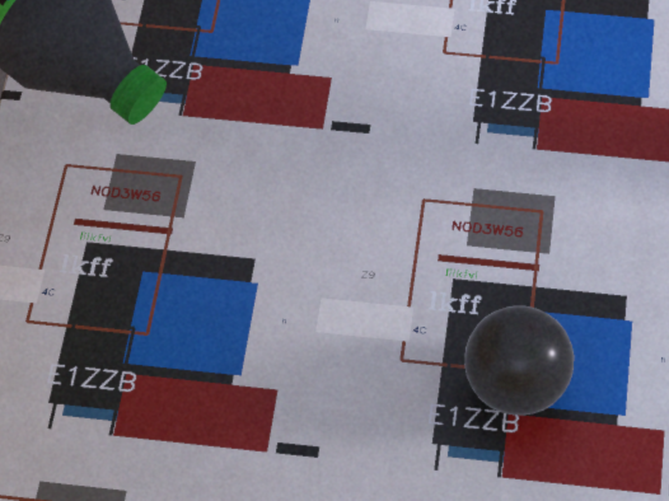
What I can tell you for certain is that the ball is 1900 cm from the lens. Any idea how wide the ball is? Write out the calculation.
1900 cm can't be right, so I'll go by the picture.
Distance from the camera ≈ 125.3 cm
Edges: (464, 360), (572, 360)
Span in pixels = 572 - 464 = 108 px
Focal length ≈ 2080 px
True span = distance from the camera * span in pixels / focal length = 125.3 * 108 / 2080 = 6.5 cm
